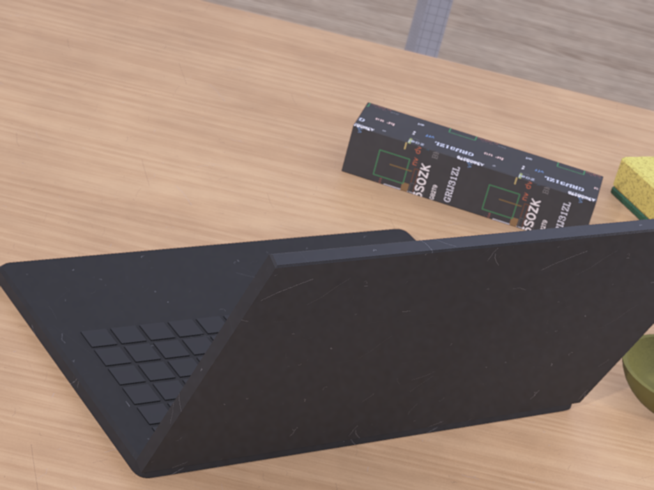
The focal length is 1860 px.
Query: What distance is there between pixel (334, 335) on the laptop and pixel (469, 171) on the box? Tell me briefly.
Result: approx 432 mm
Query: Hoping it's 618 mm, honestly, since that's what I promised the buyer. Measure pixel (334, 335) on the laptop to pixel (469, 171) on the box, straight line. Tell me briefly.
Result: Just about 432 mm.
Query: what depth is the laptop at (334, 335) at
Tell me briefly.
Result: Depth: 932 mm.
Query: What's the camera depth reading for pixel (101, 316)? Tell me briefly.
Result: Somewhere near 1095 mm.
